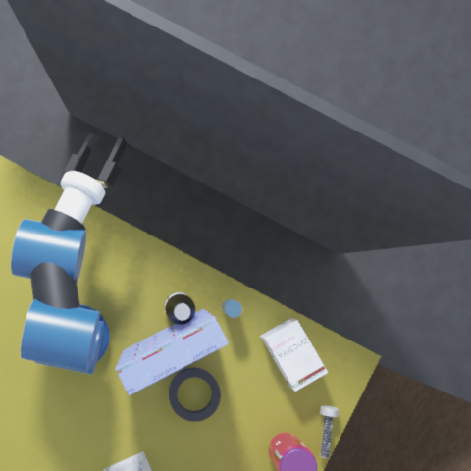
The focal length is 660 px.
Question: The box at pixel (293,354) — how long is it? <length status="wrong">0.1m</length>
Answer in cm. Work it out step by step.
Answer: Depth ~ 138.7 cm
Endpoints: (277, 325), (310, 381)
Size in the image = sqrt((310 - 277)**2 + (381 - 325)**2) = 65 px
Actual size = depth * size in the image / focal length = 138.7 * 65 / 660 = 13.7 cm
